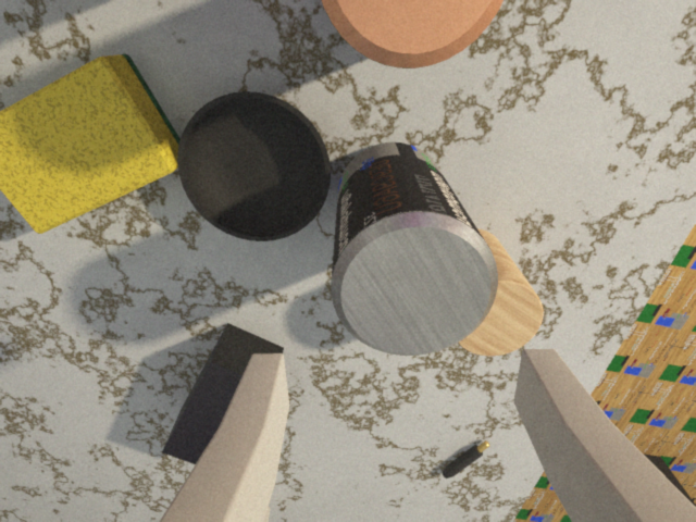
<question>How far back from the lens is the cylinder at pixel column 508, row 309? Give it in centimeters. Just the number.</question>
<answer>23.7</answer>
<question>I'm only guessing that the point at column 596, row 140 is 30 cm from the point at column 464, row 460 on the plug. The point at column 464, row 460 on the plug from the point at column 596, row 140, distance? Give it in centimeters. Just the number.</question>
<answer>27.3</answer>
